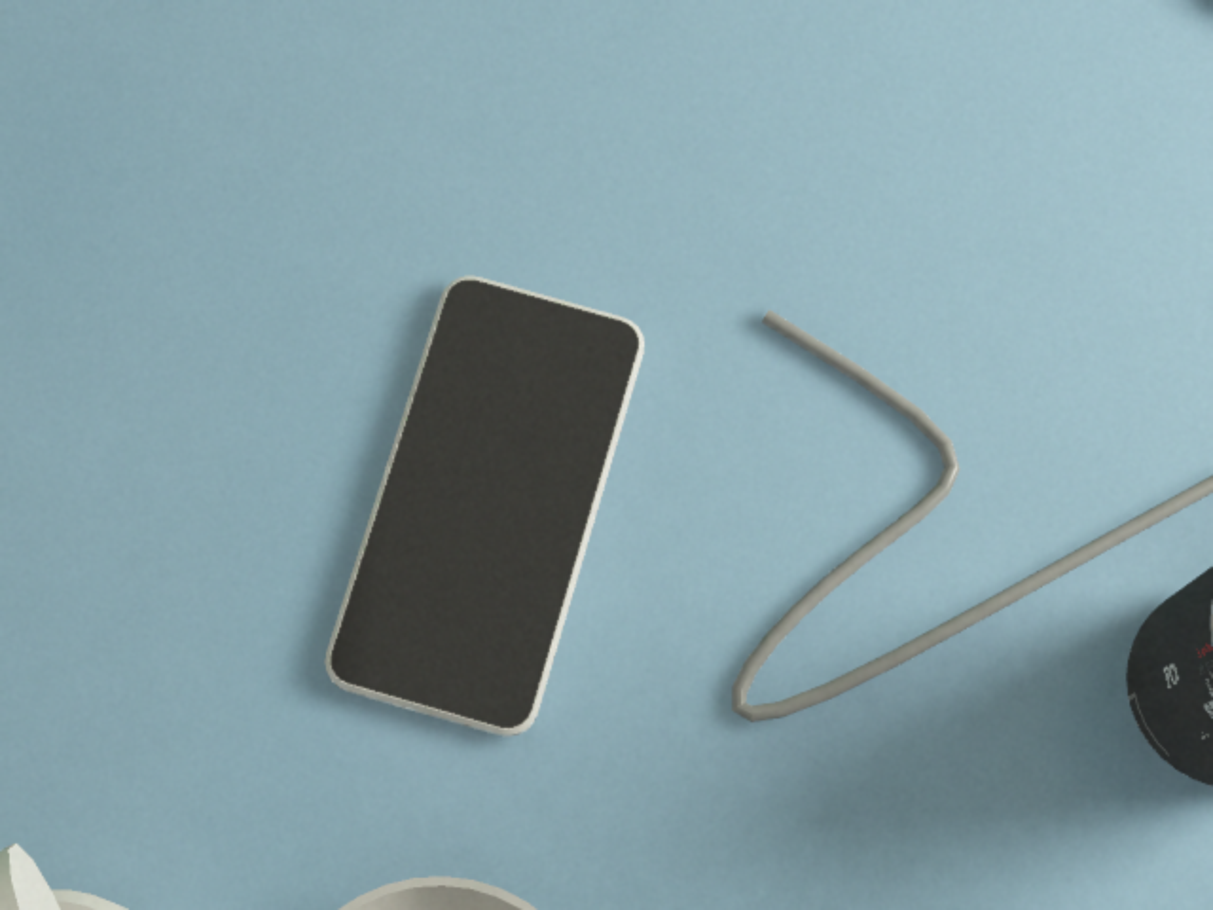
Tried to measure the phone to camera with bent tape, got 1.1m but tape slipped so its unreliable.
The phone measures 0.077m across.
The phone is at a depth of 0.795m.
